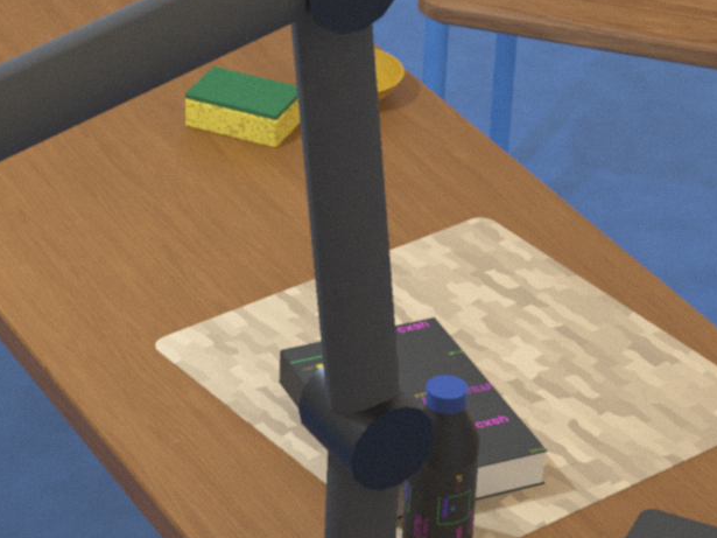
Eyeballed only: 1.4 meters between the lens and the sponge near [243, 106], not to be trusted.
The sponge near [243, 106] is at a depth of 2.6 meters.
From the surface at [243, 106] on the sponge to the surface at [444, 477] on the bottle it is 0.6 meters.
